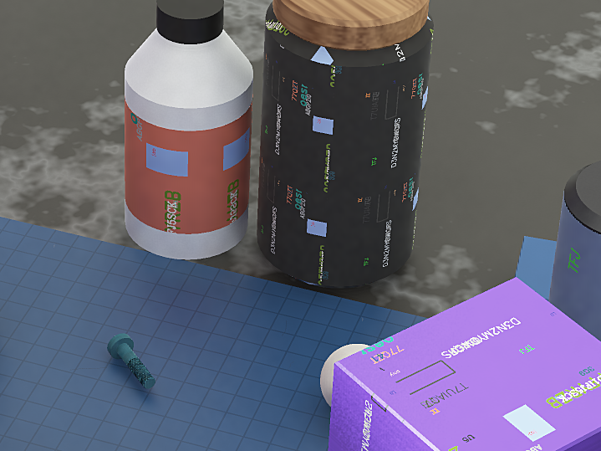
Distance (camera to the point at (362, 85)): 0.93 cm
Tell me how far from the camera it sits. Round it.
About 0.93 m, going by the photo. Is 0.93 cm a typo?
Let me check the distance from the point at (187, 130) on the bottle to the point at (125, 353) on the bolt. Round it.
0.1 m
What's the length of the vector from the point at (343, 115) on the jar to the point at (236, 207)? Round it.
0.1 m
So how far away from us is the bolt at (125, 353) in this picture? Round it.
0.94 m
